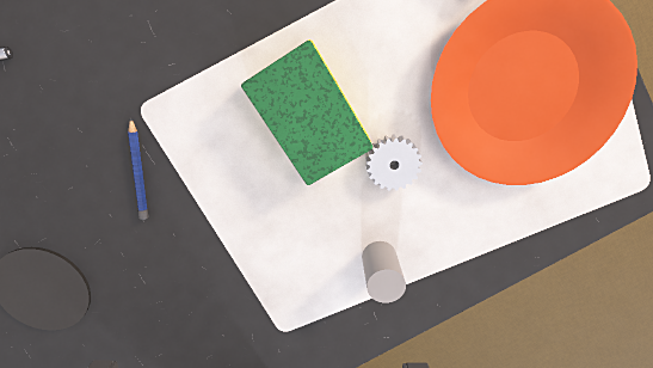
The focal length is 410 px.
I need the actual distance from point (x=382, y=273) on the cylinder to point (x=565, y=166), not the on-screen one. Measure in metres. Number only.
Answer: 0.189
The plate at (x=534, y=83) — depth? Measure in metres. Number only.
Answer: 0.363
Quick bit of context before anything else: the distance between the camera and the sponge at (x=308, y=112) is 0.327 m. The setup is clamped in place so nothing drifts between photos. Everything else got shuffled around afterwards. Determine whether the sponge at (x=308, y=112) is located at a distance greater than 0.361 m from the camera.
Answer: nope
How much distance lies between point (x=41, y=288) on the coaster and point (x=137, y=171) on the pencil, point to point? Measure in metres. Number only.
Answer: 0.177
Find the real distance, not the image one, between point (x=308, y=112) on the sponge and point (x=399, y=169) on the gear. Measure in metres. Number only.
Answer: 0.097
